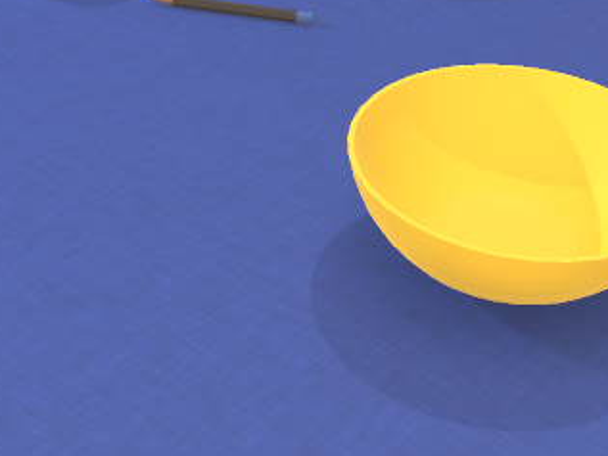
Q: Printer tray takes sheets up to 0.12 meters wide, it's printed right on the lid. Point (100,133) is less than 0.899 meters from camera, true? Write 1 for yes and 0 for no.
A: 1
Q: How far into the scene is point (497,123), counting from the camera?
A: 0.744 meters
